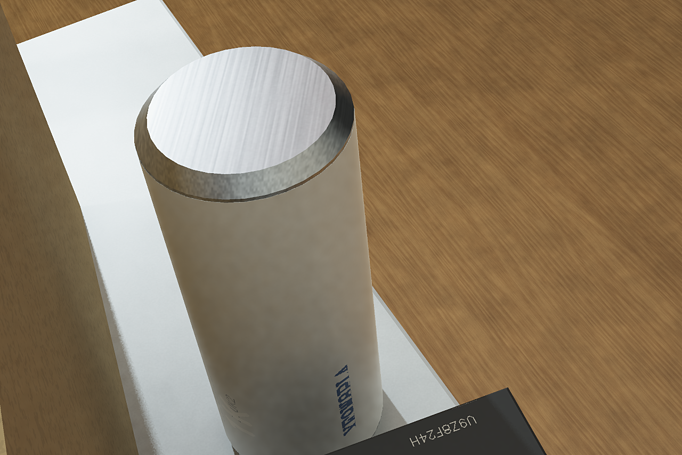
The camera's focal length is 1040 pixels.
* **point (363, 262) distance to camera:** 28 cm.
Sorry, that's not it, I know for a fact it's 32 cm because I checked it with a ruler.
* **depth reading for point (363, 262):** 32 cm.
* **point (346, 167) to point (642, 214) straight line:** 151 cm.
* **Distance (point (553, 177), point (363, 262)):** 151 cm.
